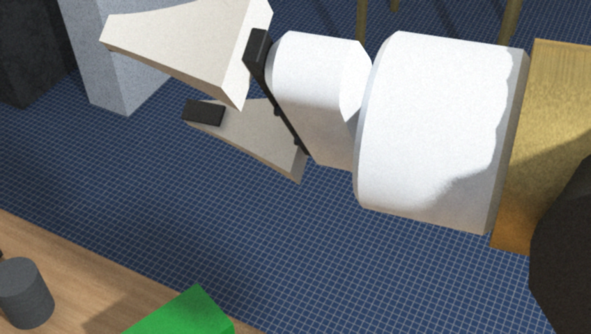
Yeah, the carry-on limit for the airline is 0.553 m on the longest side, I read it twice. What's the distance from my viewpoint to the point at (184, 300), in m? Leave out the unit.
0.517
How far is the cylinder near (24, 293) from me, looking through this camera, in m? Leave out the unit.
0.534
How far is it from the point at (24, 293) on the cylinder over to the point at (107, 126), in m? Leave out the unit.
1.269
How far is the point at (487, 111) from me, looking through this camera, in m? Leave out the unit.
0.206
